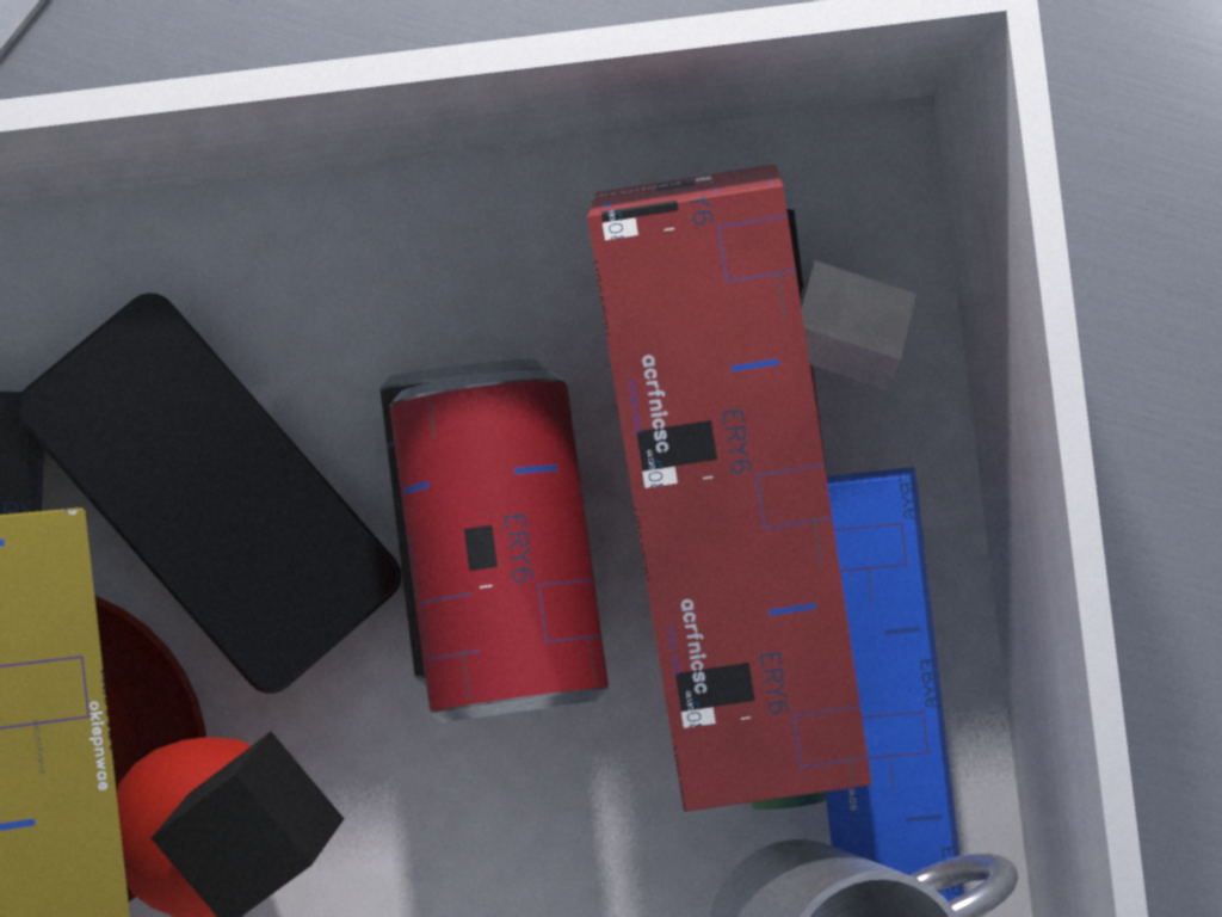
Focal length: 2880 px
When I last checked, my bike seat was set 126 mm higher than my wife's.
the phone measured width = 75 mm
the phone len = 156 mm
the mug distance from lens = 1003 mm
